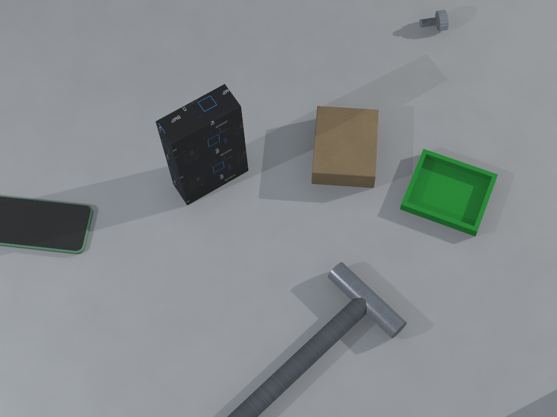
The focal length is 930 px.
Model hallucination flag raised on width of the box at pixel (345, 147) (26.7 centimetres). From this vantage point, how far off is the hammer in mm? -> 1115 mm
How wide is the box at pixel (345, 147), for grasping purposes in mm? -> 82 mm
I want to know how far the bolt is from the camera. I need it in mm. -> 1317 mm
